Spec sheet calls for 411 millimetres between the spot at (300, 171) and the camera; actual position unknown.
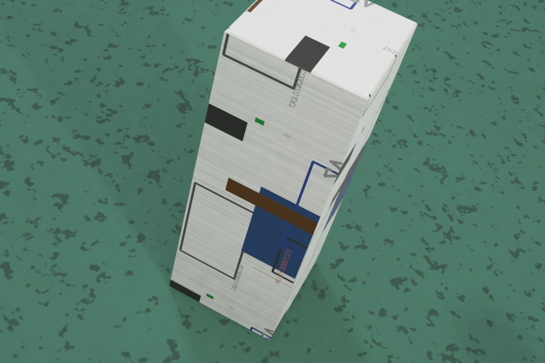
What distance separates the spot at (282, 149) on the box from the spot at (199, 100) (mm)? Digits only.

238

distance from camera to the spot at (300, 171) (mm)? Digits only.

362

